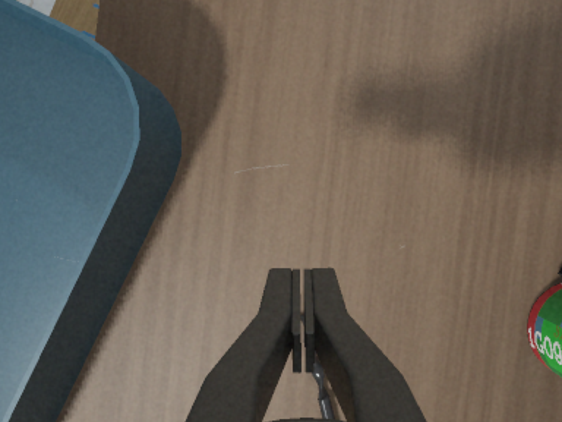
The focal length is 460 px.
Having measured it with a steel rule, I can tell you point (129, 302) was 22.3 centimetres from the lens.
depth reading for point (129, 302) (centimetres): 22.3
